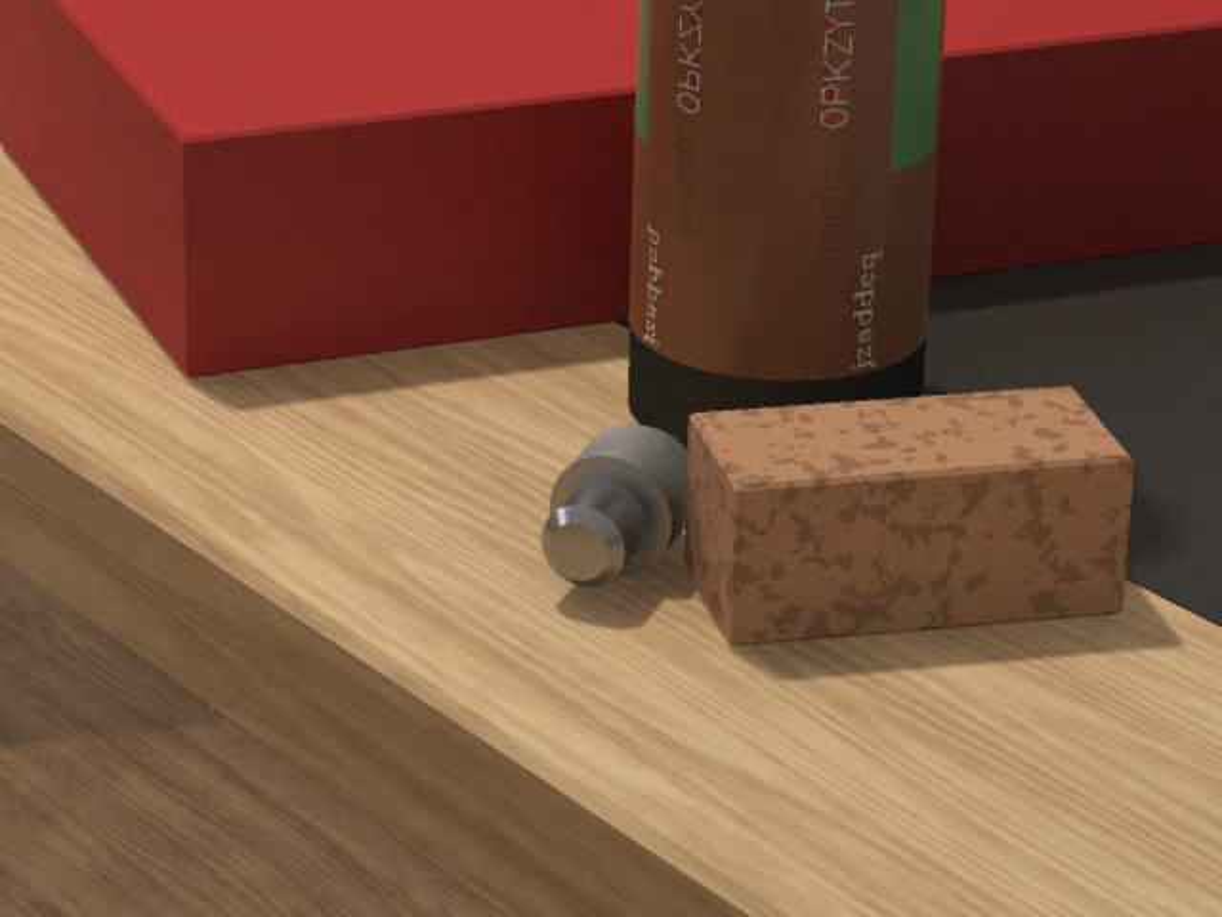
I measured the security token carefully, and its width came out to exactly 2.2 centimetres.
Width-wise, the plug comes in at 2 centimetres.
